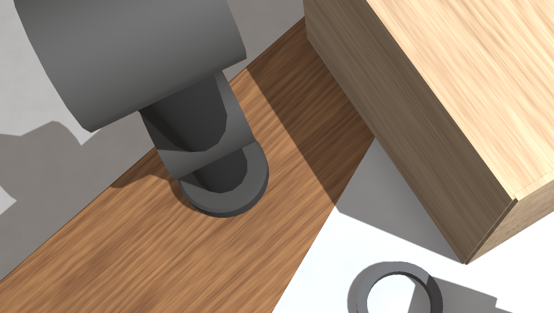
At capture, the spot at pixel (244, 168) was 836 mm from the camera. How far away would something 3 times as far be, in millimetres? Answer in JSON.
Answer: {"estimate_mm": 2508}
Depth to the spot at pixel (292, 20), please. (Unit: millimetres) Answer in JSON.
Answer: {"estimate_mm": 1555}
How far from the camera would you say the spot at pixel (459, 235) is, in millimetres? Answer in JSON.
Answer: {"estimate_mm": 776}
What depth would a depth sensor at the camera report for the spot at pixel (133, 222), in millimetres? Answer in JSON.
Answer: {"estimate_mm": 882}
